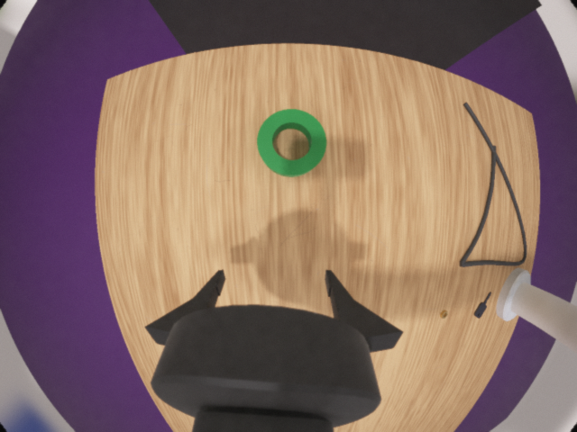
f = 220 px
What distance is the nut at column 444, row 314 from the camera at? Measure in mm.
About 213 millimetres
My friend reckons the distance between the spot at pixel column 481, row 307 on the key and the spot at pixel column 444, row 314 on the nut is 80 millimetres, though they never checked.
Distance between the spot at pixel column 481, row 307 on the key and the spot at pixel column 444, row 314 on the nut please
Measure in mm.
About 83 millimetres
